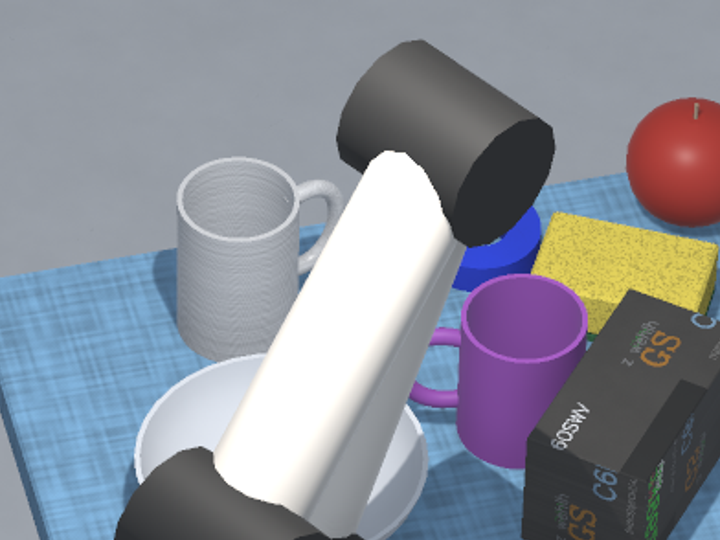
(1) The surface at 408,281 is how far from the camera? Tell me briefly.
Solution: Measured from the camera, the surface at 408,281 is 2.83 metres away.
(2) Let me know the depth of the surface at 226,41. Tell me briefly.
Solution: The distance between the lens and the surface at 226,41 is 4.84 metres.
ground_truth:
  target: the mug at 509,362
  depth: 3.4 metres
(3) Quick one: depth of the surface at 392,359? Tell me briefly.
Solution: The surface at 392,359 sits 3.04 metres from the camera.
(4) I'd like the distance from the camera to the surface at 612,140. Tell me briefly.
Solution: The camera is separated from the surface at 612,140 by 5.11 metres.
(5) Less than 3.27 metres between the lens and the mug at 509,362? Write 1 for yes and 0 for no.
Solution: 0
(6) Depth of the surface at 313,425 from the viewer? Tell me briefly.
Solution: The surface at 313,425 is at a depth of 3 metres.
